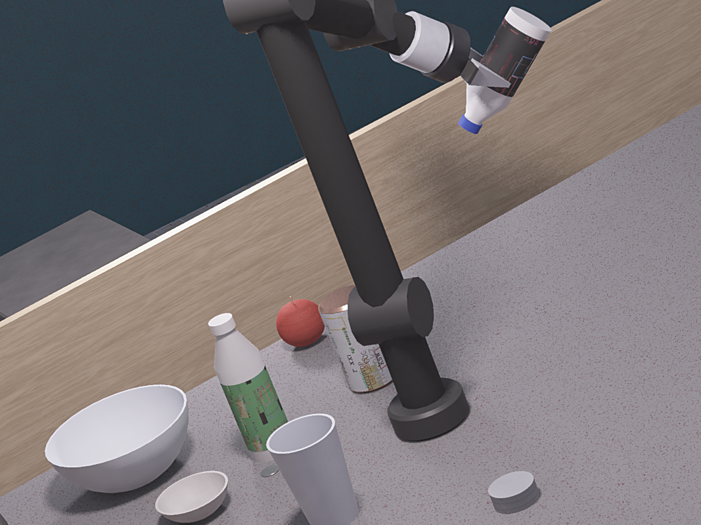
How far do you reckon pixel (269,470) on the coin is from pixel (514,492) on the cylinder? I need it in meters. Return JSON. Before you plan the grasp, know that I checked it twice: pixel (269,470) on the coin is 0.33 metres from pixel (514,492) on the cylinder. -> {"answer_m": 0.33}
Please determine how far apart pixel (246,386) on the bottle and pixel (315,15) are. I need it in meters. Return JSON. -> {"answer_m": 0.38}
